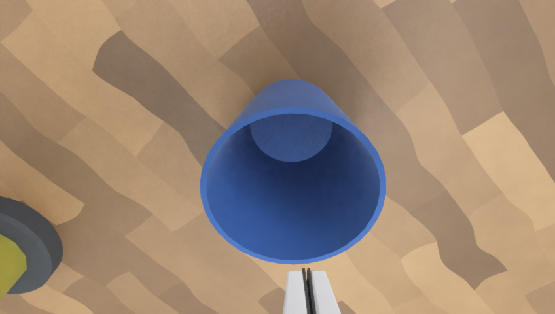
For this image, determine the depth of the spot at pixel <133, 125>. 0.26 m.
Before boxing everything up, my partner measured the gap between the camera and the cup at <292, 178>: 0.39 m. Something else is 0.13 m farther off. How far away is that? 0.52 m.
